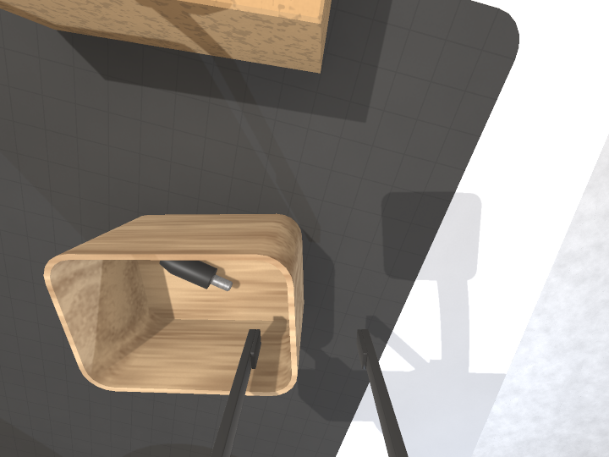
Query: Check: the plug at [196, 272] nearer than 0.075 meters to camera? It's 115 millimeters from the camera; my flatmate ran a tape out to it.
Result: Nope
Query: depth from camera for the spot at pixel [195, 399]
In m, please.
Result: 0.158
